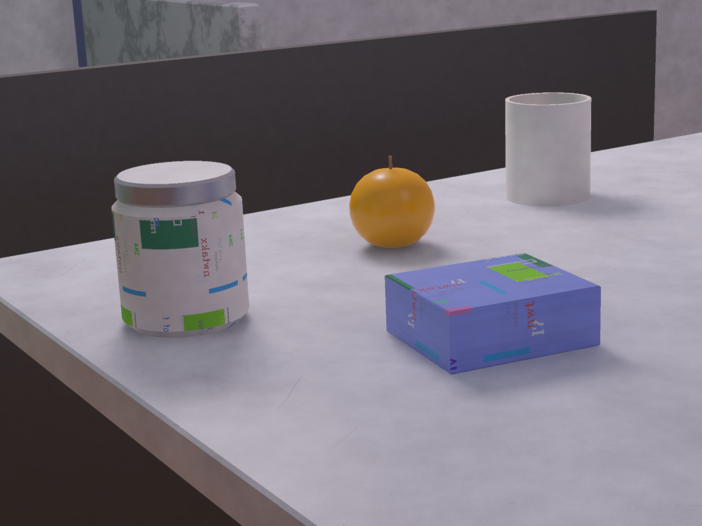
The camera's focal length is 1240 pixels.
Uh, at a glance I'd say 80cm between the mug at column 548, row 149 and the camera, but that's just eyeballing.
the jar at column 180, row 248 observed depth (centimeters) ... 77
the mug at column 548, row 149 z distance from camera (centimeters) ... 108
